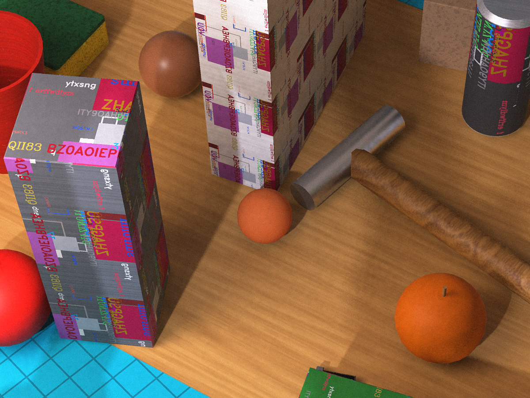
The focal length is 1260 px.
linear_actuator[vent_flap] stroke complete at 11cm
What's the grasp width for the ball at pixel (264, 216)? approx. 4.2cm
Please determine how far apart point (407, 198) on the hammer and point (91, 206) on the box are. approx. 28.5cm
